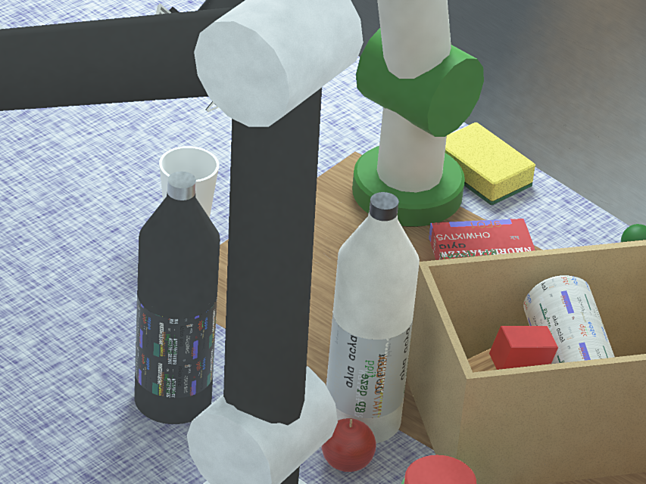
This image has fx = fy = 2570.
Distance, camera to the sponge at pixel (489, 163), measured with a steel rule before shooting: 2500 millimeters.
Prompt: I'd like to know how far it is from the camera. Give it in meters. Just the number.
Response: 2.5

